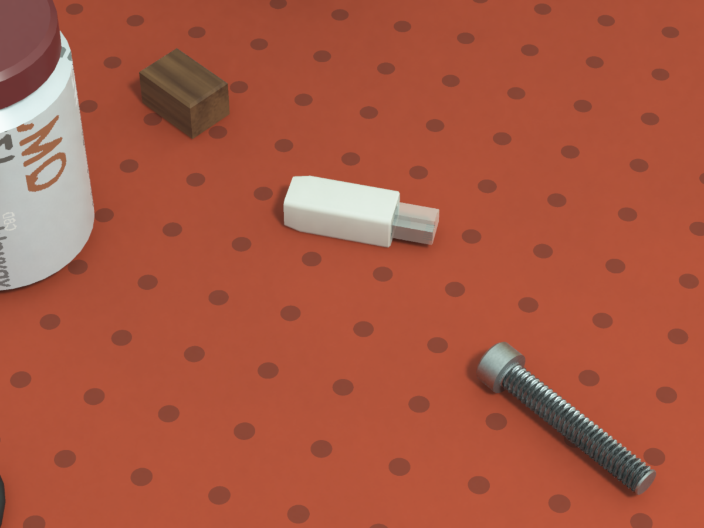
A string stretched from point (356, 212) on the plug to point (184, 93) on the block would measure 86 mm.
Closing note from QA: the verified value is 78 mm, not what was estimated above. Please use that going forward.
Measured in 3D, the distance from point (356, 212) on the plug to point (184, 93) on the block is 78 mm.
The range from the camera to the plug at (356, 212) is 563 mm.
